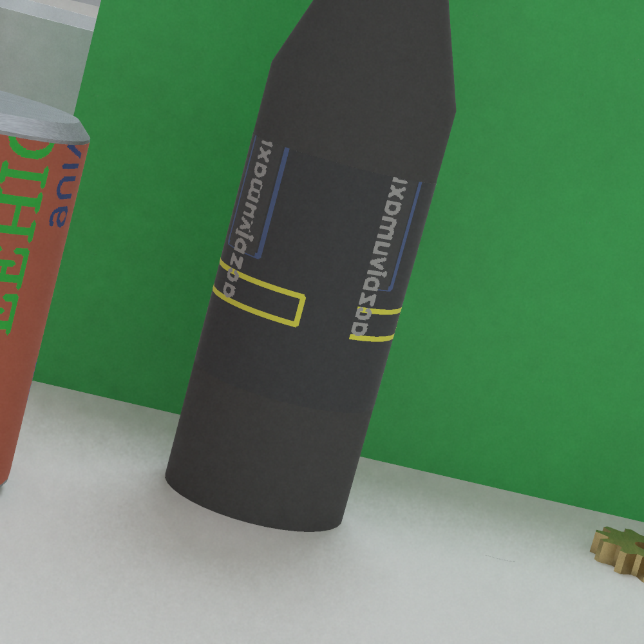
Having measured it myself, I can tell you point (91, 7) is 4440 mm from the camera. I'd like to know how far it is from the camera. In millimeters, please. 4440 mm.
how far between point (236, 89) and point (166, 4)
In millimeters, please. 36 mm.
